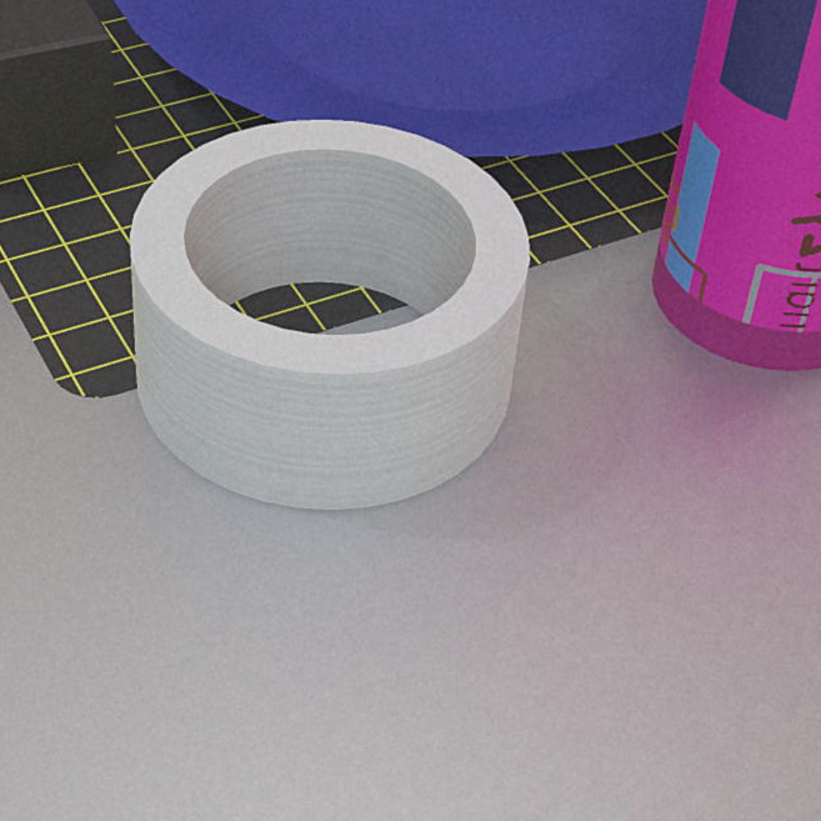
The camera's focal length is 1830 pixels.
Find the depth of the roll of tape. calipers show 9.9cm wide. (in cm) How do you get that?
True size = 9.9 cm (from the question)
Edges: (134, 314), (521, 314)
Size in the image = 521 − 134 = 387 px
Depth = focal length × true size / size in the image = 1830 × 9.9 / 387 = 46.8 cm
